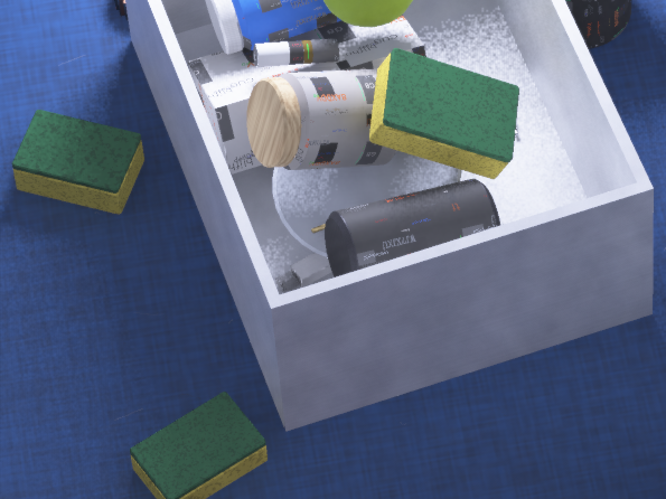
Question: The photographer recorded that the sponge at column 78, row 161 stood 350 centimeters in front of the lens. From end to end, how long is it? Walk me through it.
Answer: Distance = 350.0 cm (from the question)
Endpoints: (19, 147), (137, 175)
Apparent size = sqrt((137 - 19)^2 + (175 - 147)^2) = 121 px
Focal length ≈ 4410 px
Real size = distance * apparent size / focal length = 350.0 * 121 / 4410 = 9.6 cm
